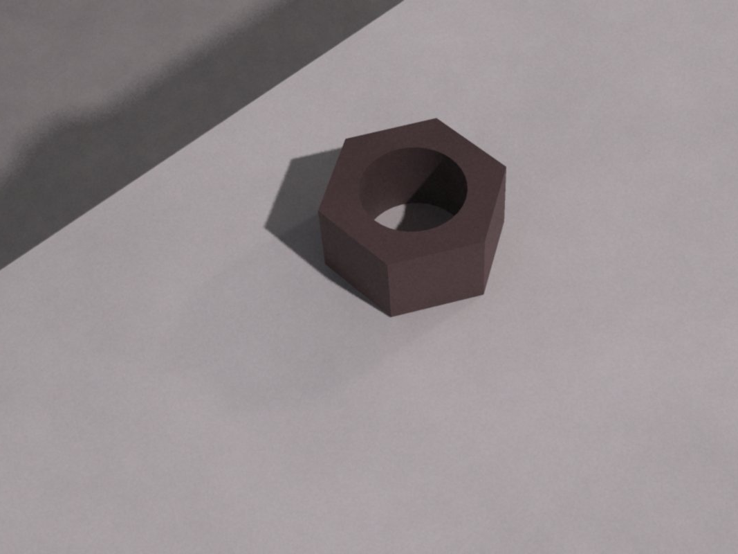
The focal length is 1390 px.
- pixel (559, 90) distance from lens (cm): 36
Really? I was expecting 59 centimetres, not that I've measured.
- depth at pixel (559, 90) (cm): 36
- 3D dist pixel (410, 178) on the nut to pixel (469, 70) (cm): 5
